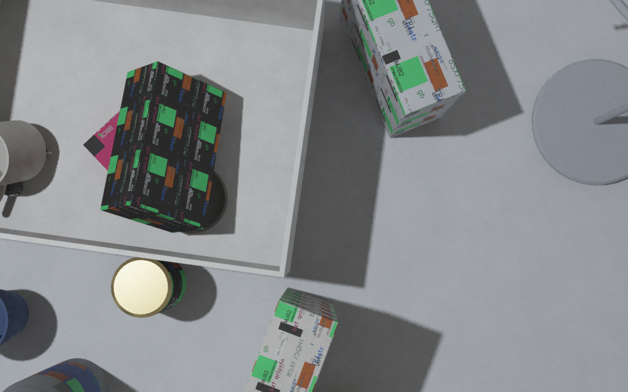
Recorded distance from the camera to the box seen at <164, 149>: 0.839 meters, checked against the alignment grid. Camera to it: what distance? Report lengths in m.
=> 0.839 meters.
